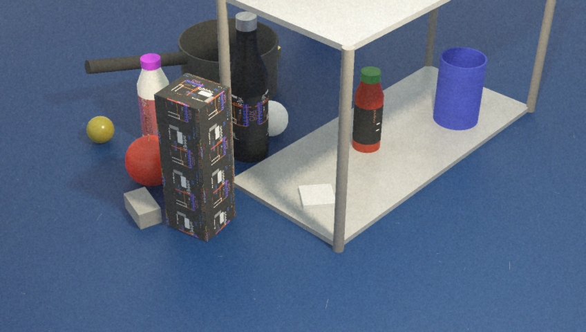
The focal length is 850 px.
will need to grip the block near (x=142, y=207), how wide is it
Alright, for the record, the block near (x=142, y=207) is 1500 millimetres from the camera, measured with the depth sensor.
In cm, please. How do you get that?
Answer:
Distance = 150.0 cm, as given
Opposite edges: (131, 215), (153, 200)
Size in pixels = sqrt((153 - 131)^2 + (215 - 200)^2) = 27 px
Real size = distance * size in pixels / focal length = 150.0 * 27 / 850 = 4.8 cm
